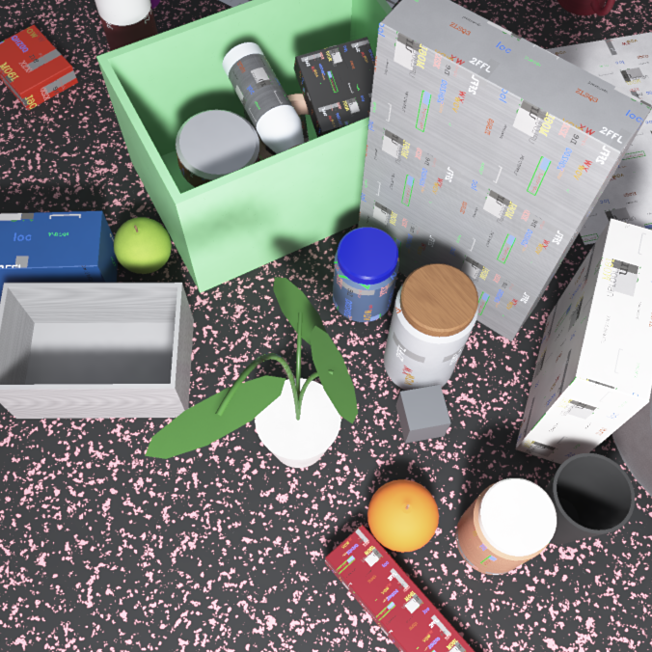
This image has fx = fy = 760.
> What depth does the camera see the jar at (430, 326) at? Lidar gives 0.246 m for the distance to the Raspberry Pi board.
About 0.675 m.
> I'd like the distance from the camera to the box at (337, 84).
About 0.788 m.
